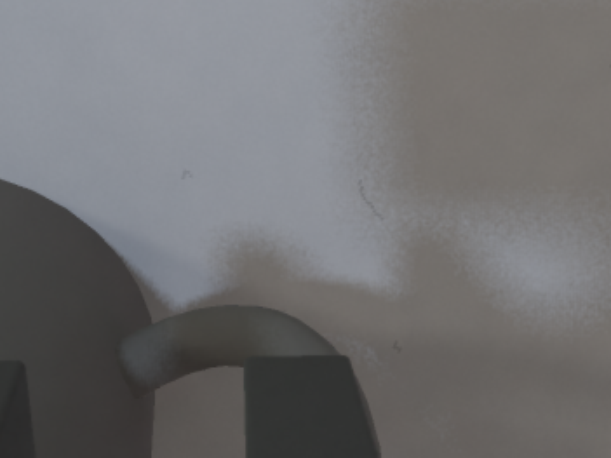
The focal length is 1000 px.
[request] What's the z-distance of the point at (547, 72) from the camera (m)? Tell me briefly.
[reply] 0.18 m.
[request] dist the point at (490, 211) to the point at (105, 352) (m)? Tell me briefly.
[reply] roughly 0.077 m
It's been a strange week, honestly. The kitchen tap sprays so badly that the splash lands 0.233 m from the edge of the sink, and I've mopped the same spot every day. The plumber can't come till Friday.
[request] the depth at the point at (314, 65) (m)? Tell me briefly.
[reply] Around 0.175 m.
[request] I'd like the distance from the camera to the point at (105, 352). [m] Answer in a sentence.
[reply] I'd say 0.157 m.
